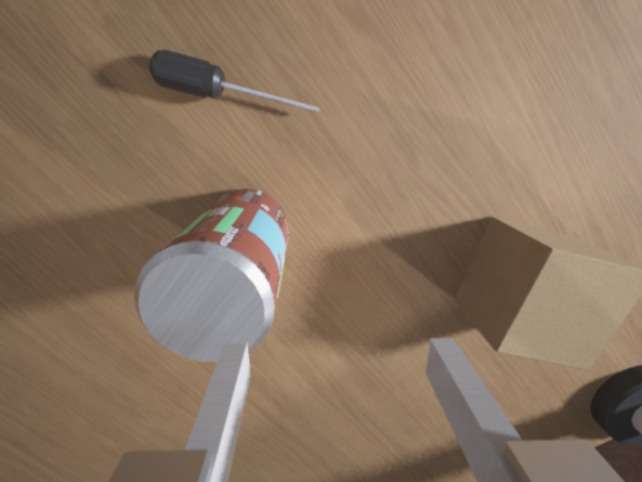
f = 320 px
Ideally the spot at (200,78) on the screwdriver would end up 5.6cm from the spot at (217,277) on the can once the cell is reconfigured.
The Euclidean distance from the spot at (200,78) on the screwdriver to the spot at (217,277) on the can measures 13.9cm.
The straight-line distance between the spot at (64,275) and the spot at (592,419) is 54.5cm.
